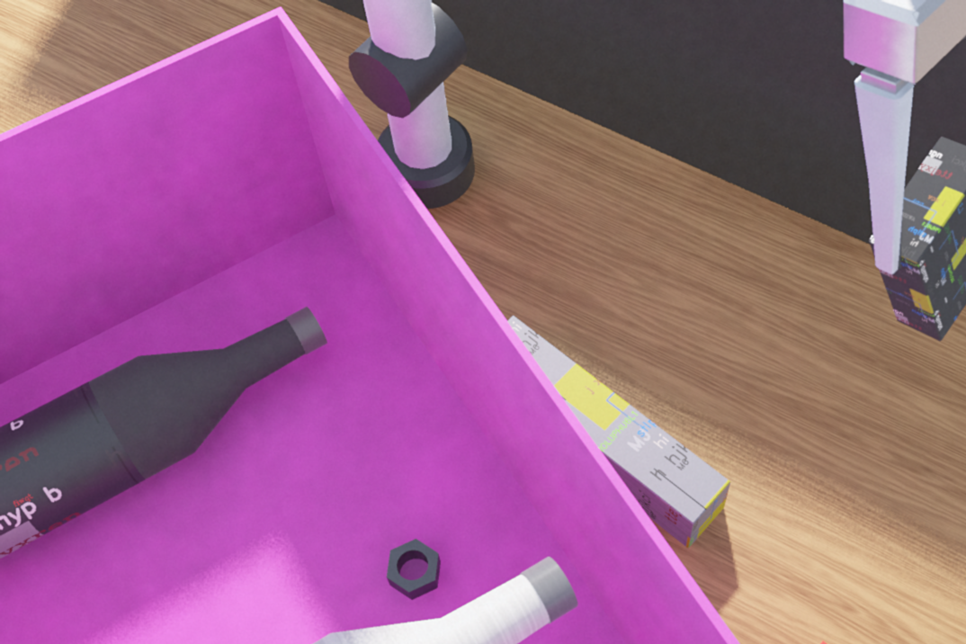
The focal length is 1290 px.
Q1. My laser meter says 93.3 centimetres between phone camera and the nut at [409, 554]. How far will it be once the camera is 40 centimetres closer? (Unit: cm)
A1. 53.3 centimetres

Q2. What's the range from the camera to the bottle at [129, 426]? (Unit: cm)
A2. 91.1 centimetres

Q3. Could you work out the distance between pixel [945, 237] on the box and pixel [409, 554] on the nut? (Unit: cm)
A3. 44.5 centimetres

